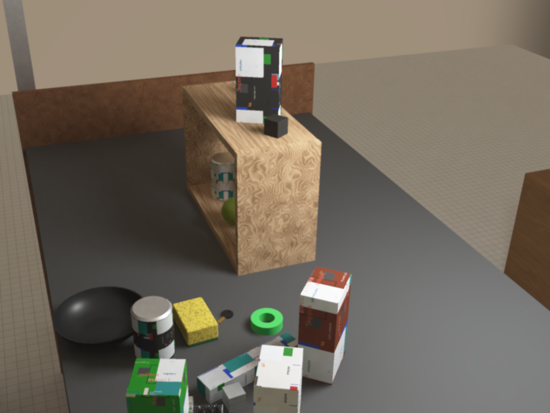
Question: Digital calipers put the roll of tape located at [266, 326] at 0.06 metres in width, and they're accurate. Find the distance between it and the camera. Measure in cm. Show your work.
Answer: Real span = 6.0 cm (your figure)
Edges: (251, 321), (282, 321)
Span in pixels = 282 - 251 = 31 px
Focal length ≈ 670 px
Depth = focal length · real span / span in pixels = 670 · 6.0 / 31 = 129.7 cm
